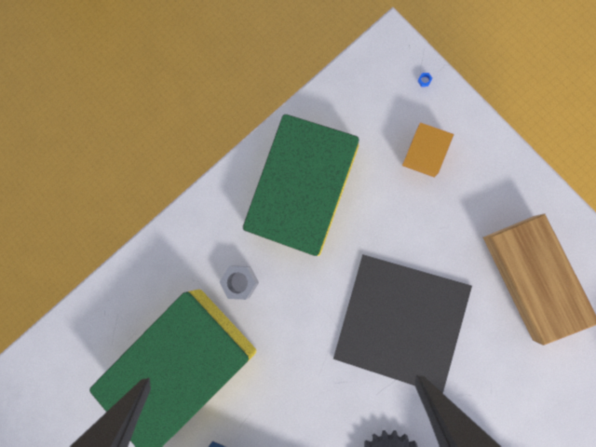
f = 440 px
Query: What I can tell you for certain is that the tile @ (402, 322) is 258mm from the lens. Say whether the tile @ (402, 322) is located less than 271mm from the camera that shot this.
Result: Yes.
